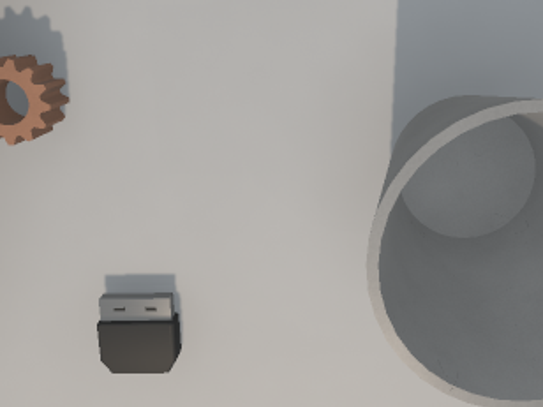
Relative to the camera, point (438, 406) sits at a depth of 27.7 cm.
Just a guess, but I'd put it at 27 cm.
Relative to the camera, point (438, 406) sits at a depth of 27.7 cm.
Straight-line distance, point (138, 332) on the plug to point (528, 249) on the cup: 14.9 cm.
